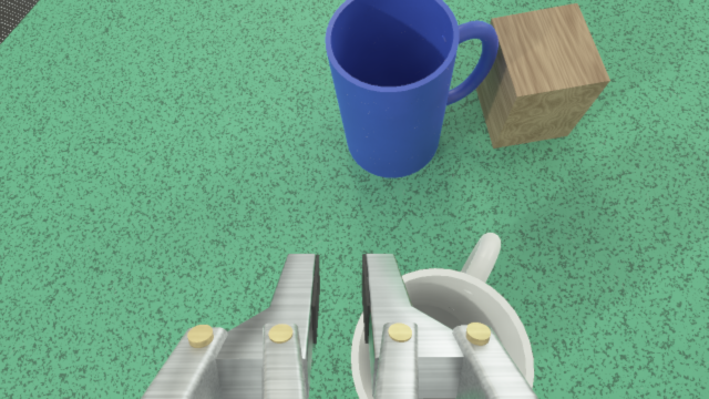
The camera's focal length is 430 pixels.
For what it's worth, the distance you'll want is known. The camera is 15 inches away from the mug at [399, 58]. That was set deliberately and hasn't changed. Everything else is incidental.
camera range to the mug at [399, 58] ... 15 inches
